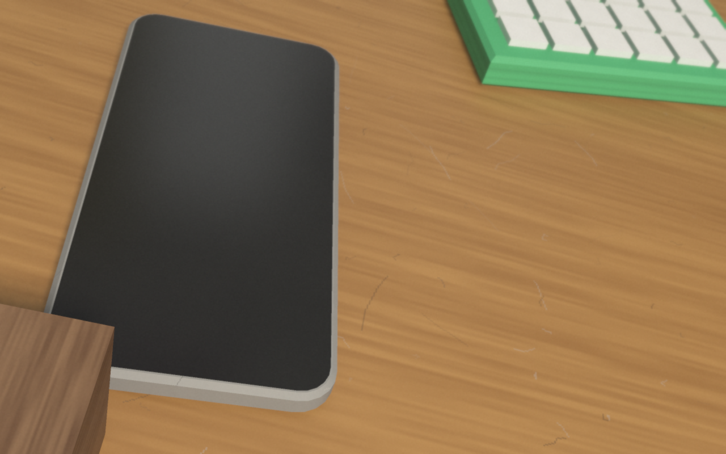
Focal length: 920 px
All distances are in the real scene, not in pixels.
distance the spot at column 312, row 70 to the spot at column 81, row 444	0.178 metres.
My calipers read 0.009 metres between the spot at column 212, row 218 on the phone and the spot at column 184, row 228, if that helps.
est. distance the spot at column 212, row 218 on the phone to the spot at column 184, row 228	0.009 metres.
